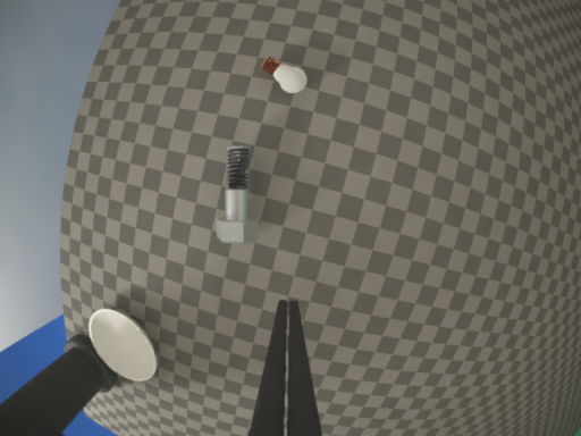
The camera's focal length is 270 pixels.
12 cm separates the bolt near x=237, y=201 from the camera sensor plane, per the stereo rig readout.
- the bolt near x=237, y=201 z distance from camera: 12 cm
